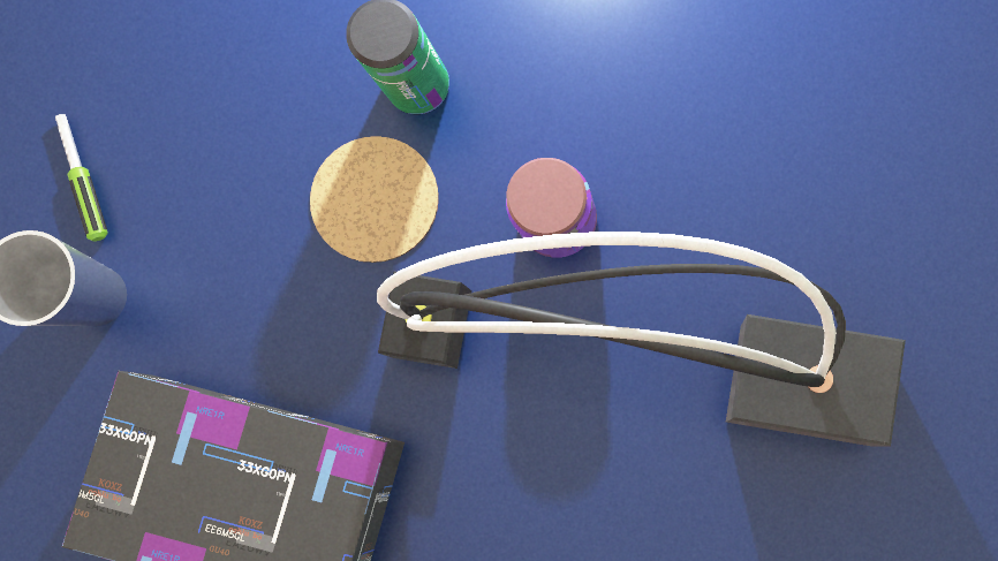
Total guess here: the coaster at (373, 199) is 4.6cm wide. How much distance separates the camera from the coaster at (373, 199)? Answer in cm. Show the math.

Physical span ~ 10.4 cm
Opposite edges: (318, 171), (430, 227)
Span in the image = sqrt((430 - 318)**2 + (227 - 171)**2) = 125 px
Focal length ~ 1230 px
Distance from the camera = focal length * physical span / span in the image = 1230 * 10.4 / 125 = 102.3 cm
